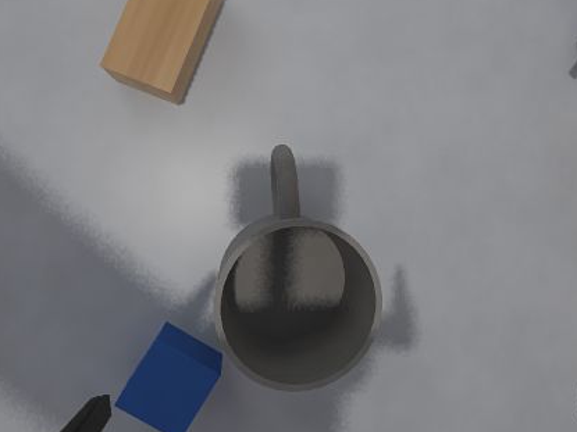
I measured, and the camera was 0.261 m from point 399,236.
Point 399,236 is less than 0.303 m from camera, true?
yes
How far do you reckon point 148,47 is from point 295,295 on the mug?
0.124 m
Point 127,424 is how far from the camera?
0.253 m
